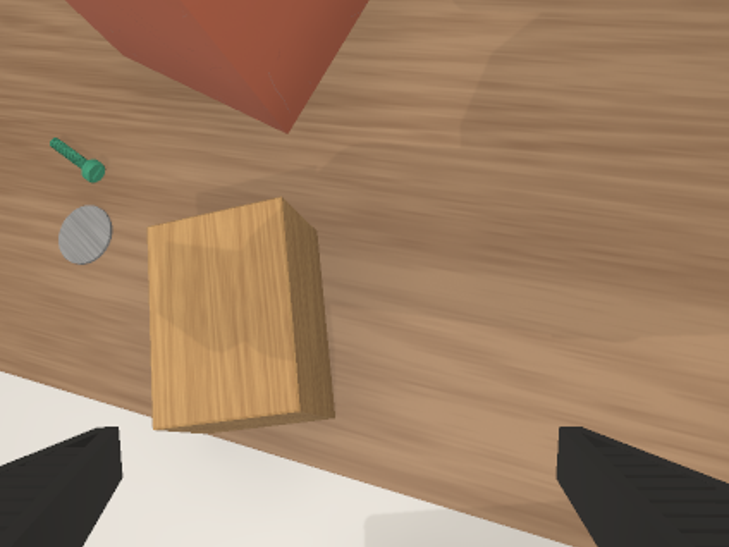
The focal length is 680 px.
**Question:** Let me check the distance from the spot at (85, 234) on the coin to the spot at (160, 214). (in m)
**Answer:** 0.035 metres.

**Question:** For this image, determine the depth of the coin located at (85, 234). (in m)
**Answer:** 0.276 metres.

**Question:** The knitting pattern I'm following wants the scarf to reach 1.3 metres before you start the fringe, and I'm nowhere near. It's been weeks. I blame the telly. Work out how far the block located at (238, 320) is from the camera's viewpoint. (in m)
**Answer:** 0.209 metres.

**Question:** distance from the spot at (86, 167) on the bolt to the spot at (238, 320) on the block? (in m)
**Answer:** 0.117 metres.

